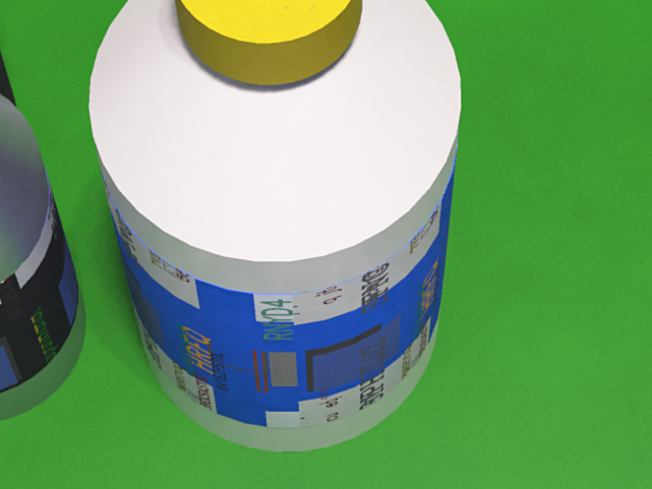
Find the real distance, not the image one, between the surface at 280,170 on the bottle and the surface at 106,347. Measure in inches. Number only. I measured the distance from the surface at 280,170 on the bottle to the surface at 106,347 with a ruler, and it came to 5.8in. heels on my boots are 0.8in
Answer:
5.8
